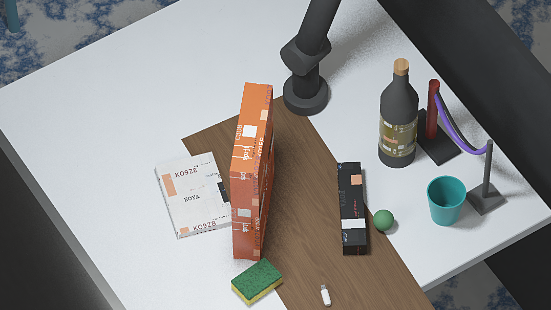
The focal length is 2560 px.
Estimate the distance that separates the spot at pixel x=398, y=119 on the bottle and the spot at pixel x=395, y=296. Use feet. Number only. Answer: 1.1
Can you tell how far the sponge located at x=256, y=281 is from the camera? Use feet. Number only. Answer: 16.4
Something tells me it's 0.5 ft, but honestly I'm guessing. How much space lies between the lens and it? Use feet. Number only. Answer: 16.4
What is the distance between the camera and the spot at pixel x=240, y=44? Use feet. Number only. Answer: 17.6
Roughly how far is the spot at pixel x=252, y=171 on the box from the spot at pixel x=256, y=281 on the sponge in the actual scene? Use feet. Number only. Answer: 0.9
